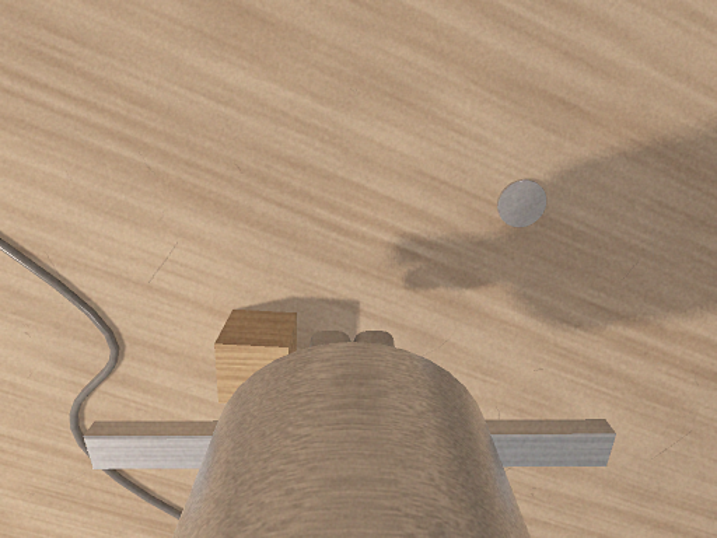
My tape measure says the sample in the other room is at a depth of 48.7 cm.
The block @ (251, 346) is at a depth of 16.2 cm.
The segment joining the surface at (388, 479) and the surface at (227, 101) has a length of 13.8 cm.
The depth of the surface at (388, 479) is 6.2 cm.
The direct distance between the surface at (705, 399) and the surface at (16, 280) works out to 30.7 cm.
